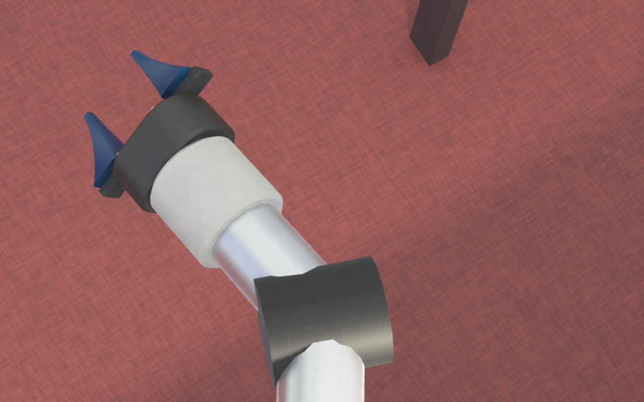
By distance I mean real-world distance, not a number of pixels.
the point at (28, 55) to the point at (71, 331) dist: 39.1 centimetres
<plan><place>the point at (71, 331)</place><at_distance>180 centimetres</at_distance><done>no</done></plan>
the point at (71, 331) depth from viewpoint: 177.8 centimetres
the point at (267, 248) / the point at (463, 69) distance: 120.8 centimetres
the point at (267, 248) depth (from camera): 74.8 centimetres
